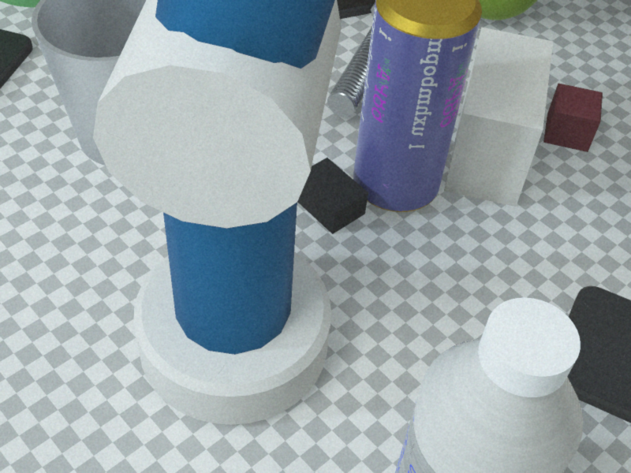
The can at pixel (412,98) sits 44.1 centimetres from the camera.
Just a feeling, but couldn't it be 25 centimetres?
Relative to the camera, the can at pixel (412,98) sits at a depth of 44.1 centimetres.
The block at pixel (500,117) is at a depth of 47.9 centimetres.
